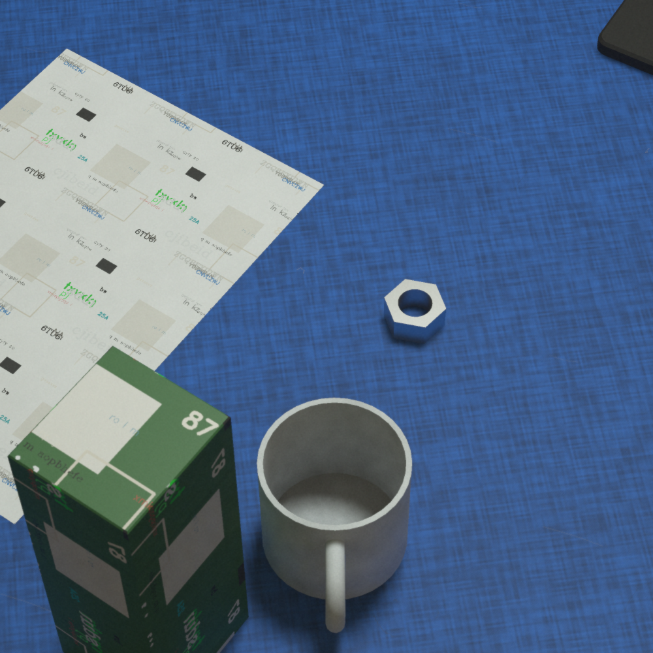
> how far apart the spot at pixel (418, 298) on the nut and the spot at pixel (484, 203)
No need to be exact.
It's about 4 inches.
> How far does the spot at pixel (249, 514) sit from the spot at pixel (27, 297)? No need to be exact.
They're about 8 inches apart.
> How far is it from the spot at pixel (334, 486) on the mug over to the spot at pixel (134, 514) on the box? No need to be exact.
Straight line: 10 inches.
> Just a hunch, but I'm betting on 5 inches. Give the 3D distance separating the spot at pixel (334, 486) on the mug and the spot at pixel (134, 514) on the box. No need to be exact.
~10 inches
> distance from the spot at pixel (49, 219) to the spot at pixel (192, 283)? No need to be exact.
They're about 4 inches apart.
